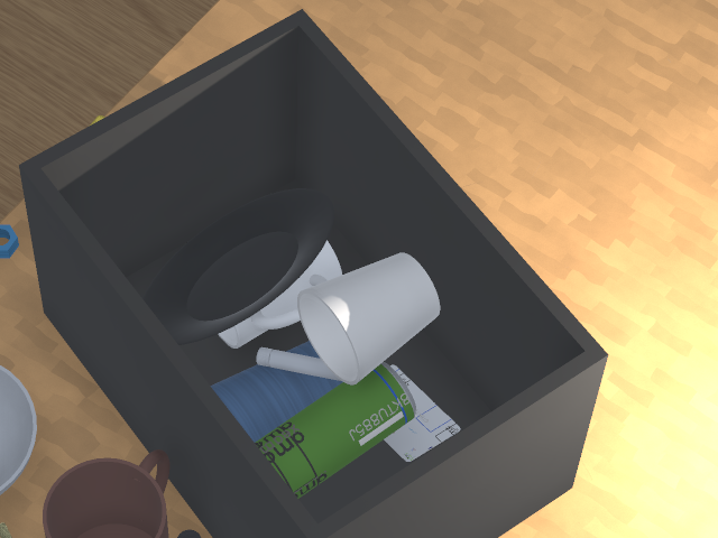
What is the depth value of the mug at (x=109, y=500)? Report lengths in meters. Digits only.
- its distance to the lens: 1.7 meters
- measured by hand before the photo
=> 1.7
